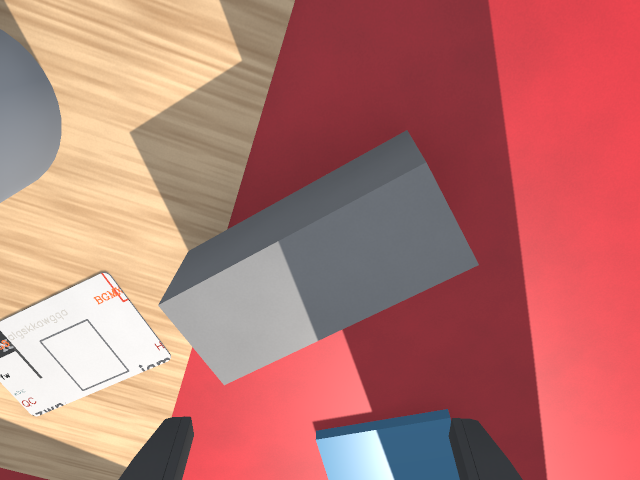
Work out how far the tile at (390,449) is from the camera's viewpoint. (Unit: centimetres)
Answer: 26.8 cm
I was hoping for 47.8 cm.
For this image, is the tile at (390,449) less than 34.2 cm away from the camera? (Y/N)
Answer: Y
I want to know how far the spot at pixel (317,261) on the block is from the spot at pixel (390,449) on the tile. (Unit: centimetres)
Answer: 14 cm
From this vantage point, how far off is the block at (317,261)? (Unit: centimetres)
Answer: 17.8 cm
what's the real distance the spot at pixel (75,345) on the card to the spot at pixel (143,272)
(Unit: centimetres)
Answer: 5.5 cm
